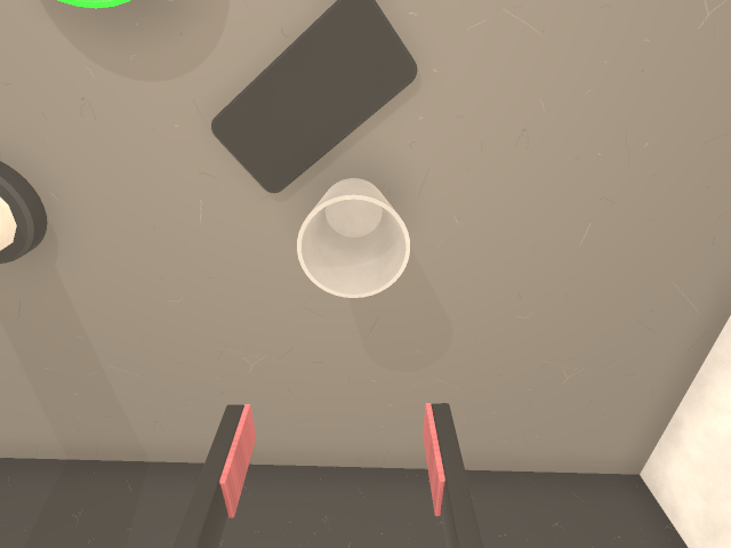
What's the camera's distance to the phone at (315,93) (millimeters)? approximately 312 mm
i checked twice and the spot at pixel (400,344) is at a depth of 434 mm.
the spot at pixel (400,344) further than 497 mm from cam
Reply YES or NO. NO
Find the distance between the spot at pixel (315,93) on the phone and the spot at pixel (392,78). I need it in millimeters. approximately 57 mm
